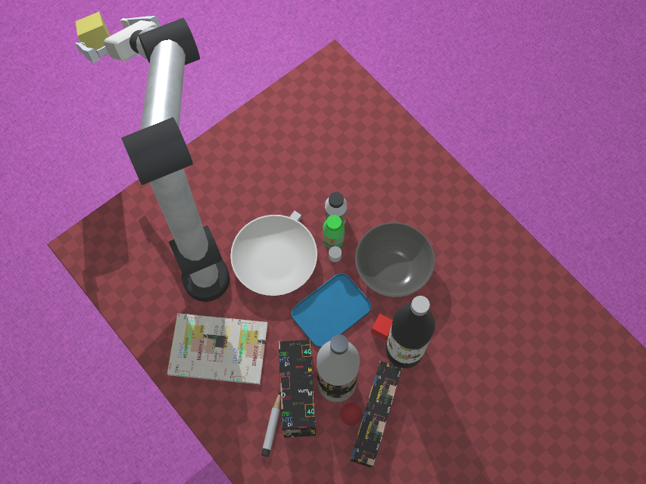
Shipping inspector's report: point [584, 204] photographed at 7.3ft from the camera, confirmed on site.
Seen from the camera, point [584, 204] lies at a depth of 7.3ft.
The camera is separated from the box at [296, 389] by 4.5ft.
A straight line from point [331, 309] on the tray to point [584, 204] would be 3.3ft long.
